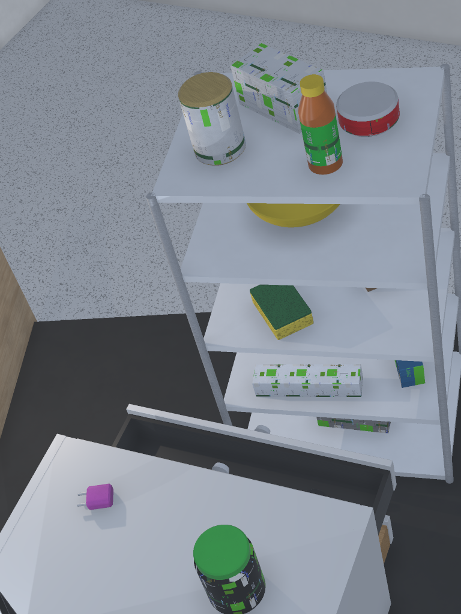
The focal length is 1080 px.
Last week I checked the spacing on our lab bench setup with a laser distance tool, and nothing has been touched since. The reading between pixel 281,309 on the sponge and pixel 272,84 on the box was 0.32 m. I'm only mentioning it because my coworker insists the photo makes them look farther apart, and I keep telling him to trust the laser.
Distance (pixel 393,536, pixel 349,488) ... 0.11 m
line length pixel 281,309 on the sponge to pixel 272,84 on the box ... 0.32 m
